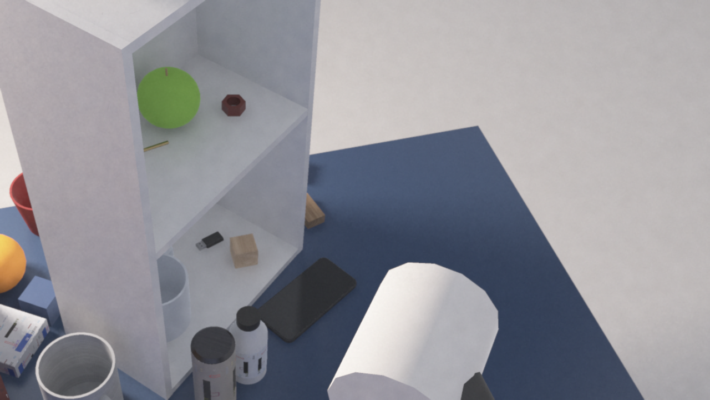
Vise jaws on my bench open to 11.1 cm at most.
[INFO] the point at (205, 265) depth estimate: 129.1 cm
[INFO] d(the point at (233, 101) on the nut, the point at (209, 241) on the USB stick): 28 cm
